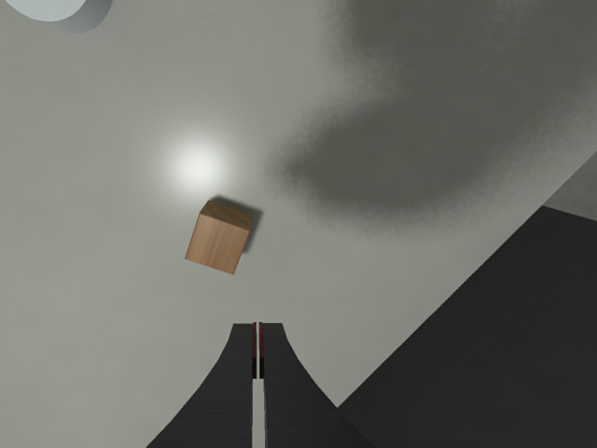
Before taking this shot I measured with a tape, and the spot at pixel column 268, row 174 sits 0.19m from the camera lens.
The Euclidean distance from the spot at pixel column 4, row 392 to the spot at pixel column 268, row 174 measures 0.278m.
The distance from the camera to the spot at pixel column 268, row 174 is 0.19m.
